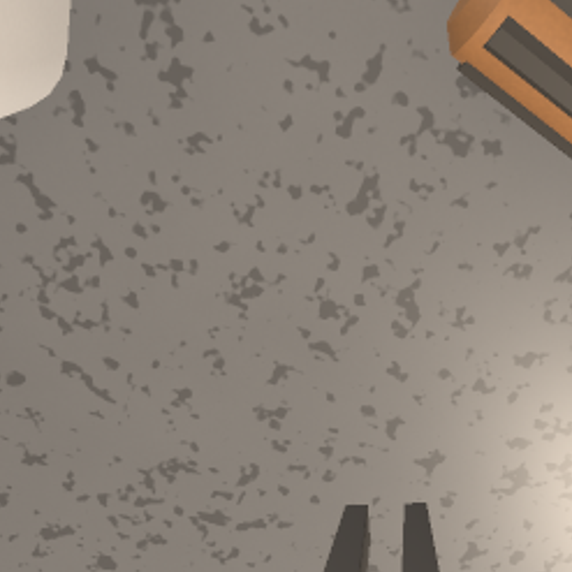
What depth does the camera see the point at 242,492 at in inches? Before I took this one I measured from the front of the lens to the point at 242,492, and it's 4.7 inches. 4.7
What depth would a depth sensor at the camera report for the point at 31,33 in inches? 3.3
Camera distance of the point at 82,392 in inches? 4.5
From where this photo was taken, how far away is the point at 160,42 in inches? 3.6
